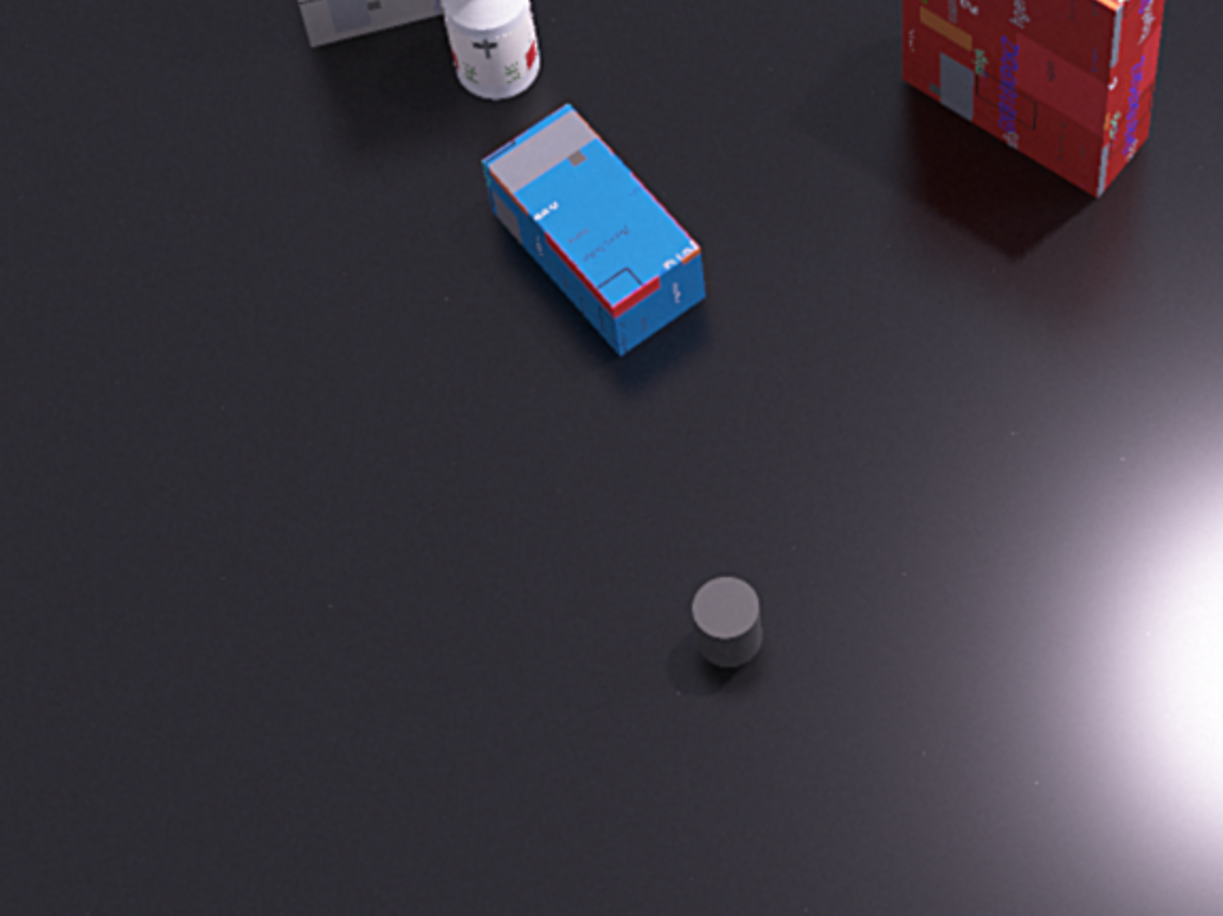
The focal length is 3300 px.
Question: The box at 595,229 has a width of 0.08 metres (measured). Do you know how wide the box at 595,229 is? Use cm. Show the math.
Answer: Actual size = 8.0 cm (given)
Answer: 8.0 cm
